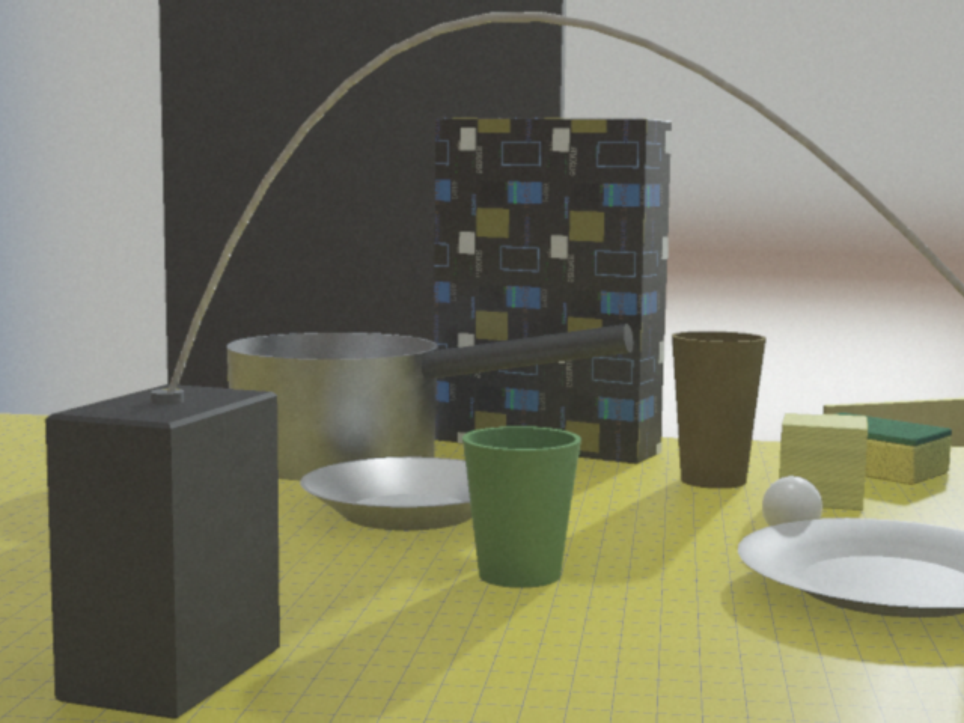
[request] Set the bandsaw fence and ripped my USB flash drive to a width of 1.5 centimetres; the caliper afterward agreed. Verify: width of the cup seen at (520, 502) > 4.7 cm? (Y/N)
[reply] Y
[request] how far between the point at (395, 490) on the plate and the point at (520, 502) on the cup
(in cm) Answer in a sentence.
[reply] As the crow flies, the point at (395, 490) on the plate to the point at (520, 502) on the cup is 24 cm.
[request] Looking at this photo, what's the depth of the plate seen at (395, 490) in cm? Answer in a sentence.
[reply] In camera coordinates, the plate seen at (395, 490) has a depth of 97.7 cm.
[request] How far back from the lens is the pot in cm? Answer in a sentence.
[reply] The range from the camera to the pot is 102.8 cm.
